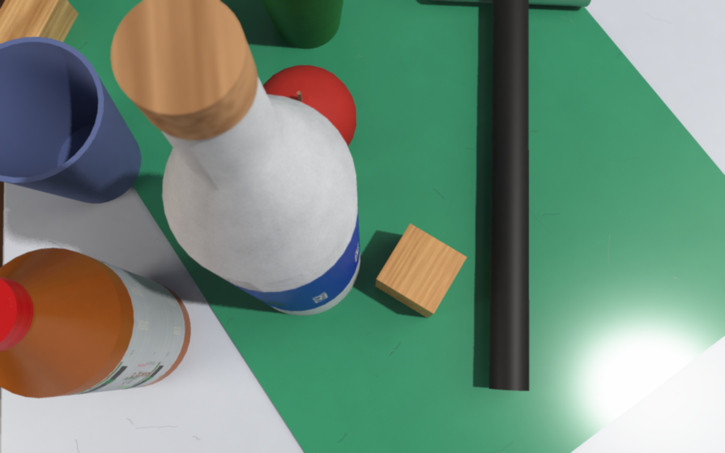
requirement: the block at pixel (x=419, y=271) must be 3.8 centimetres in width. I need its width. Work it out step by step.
Distance ≈ 40.0 cm
Endpoints: (391, 254), (448, 288)
Size in the image = sqrt((448 - 391)^2 + (288 - 254)^2) = 66 px
Focal length ≈ 670 px
Physical size = distance * size in the image / focal length = 40.0 * 66 / 670 = 3.9 cm
